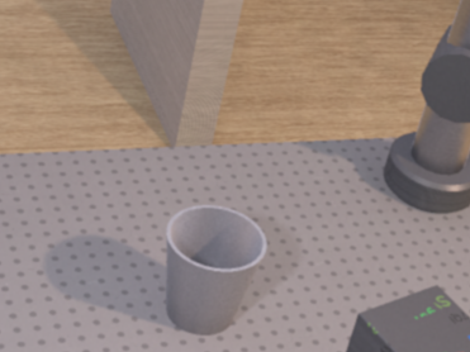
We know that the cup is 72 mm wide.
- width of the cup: 72 mm
